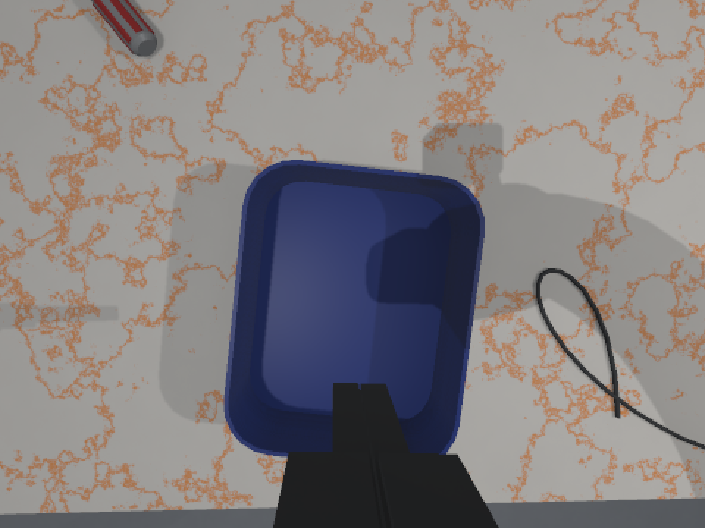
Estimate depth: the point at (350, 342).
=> About 11.2 inches.
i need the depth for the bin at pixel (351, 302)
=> It's roughly 11.2 inches from the lens.
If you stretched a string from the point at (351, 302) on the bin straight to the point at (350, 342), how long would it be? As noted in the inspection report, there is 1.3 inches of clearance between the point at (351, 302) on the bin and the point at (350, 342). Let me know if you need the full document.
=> 1.3 inches
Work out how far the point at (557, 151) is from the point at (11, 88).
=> Straight line: 17.4 inches.
